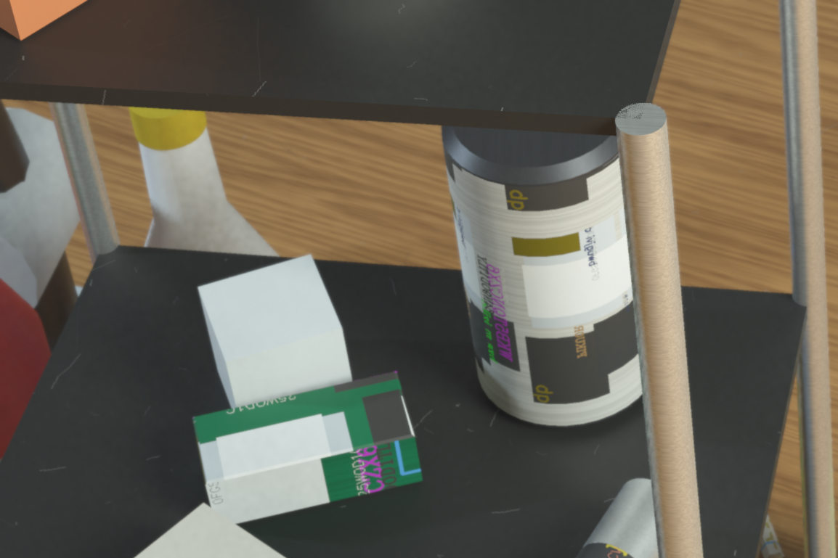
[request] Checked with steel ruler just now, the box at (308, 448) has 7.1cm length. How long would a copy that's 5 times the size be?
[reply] 35.5cm
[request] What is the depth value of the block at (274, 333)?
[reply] about 96.1cm
